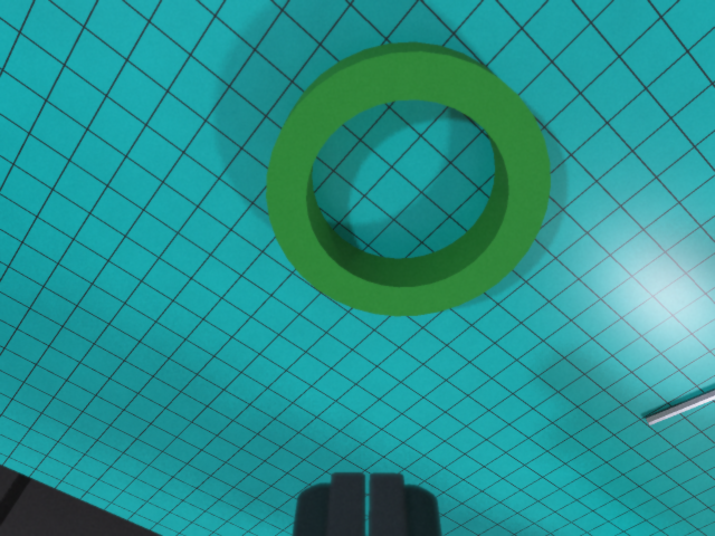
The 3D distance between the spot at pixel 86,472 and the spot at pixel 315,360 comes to 7 in.
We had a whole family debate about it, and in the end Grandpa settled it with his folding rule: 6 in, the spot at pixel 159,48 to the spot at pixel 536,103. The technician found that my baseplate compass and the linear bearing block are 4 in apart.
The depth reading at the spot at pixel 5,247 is 10 in.
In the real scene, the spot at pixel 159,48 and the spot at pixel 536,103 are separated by 6 in, point to point.
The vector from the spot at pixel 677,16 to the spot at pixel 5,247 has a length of 12 in.
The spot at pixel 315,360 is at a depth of 11 in.
